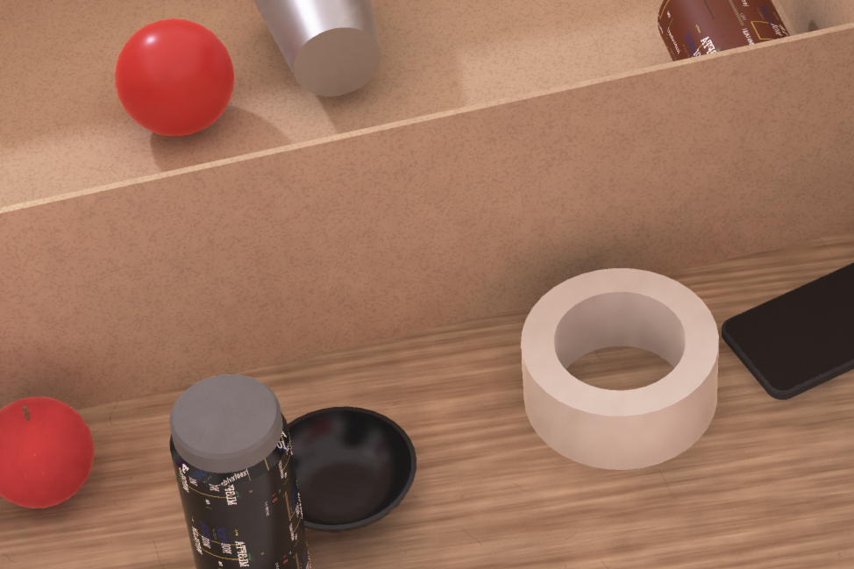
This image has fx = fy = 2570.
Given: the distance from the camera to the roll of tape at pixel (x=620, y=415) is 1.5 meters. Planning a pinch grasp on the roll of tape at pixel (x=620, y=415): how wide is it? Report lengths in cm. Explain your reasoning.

Distance from the camera ≈ 150.0 cm (from the question)
Edge pixels: (523, 369), (717, 369)
Size in pixels = 717 - 523 = 194 px
True size = distance from the camera · size in pixels / focal length = 150.0 · 194 / 2570 = 11.3 cm
